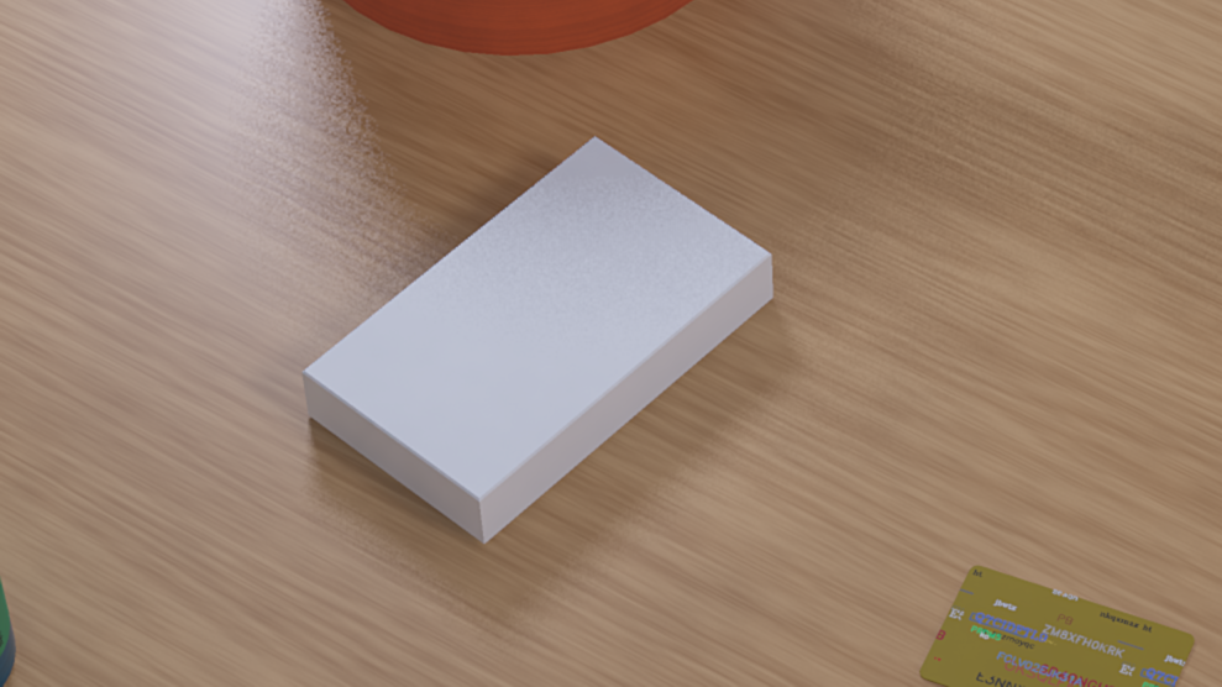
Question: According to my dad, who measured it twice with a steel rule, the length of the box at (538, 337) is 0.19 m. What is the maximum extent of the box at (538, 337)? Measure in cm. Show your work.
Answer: True size ~ 19.0 cm (as stated)
There's nothing to calculate: the length is 19.0 cm.
